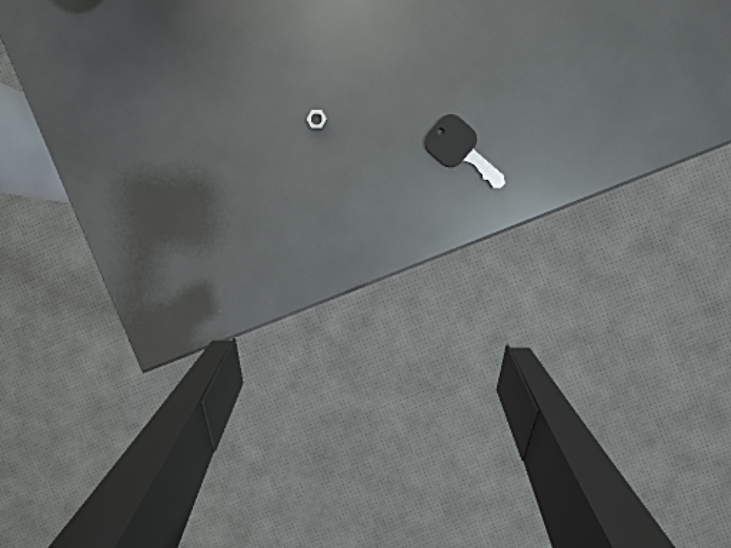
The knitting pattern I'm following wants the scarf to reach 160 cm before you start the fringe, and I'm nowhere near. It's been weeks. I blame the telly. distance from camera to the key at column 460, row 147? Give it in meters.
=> Approximately 0.223 m
